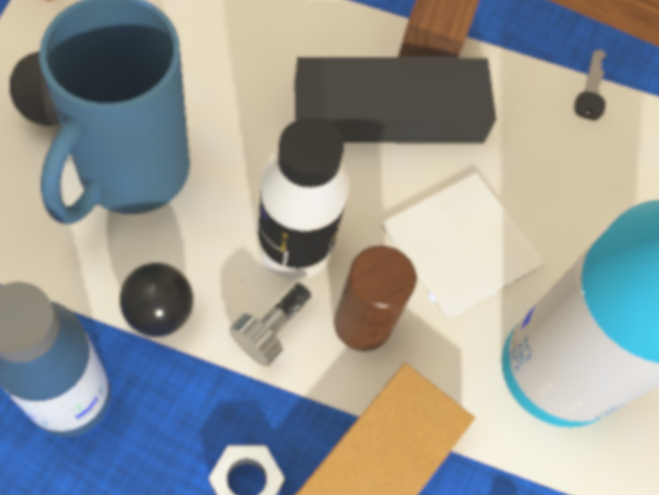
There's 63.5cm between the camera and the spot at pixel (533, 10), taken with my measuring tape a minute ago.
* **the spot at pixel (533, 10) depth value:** 63.5cm
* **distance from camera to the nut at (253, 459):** 45.6cm
